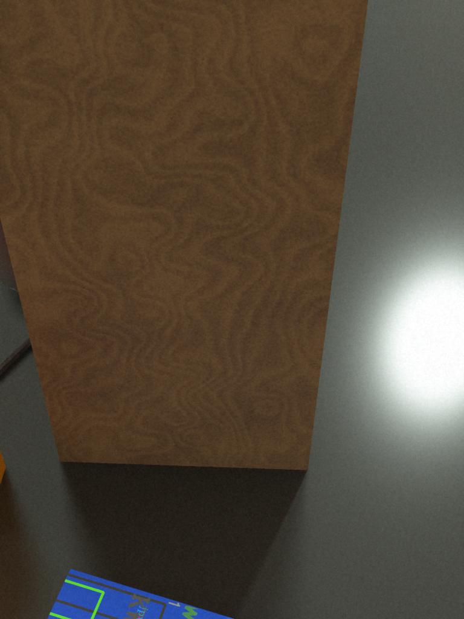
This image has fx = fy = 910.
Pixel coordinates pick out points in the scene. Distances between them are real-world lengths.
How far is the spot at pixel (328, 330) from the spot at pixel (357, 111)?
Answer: Straight line: 29.5 centimeters.
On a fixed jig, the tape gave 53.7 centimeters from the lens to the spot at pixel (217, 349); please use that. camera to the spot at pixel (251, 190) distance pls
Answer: 44.5 centimeters from the camera.
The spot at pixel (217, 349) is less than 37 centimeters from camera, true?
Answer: no
